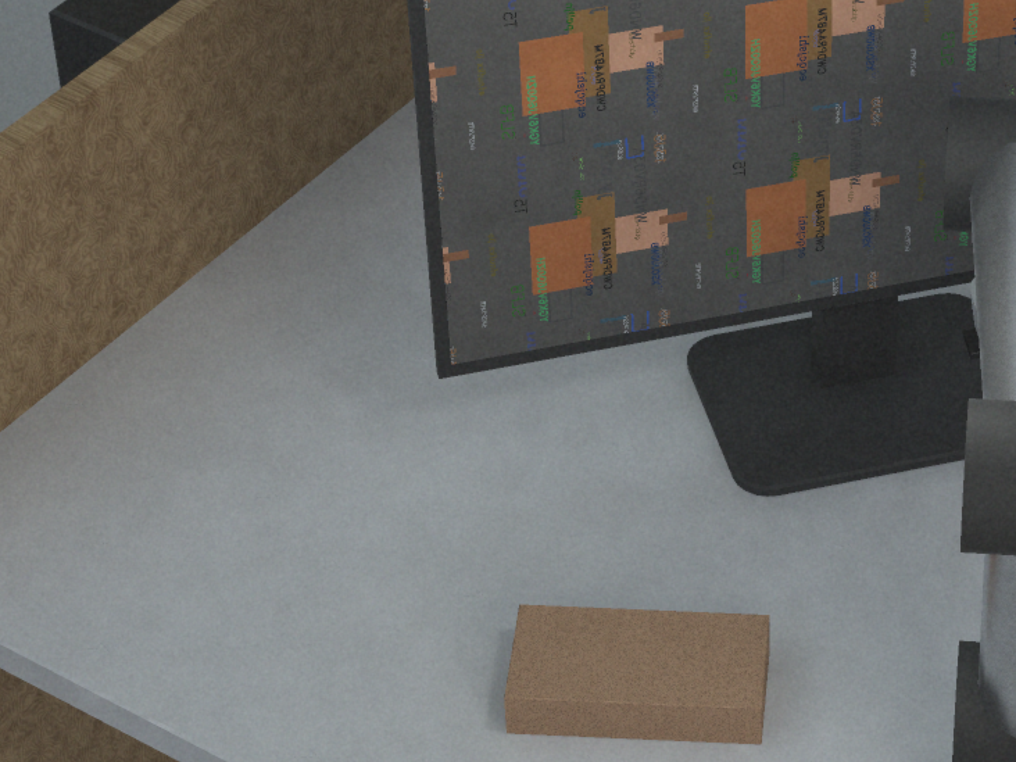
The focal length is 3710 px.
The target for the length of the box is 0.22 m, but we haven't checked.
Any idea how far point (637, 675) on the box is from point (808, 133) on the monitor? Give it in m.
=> 0.38 m
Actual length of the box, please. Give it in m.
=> 0.16 m
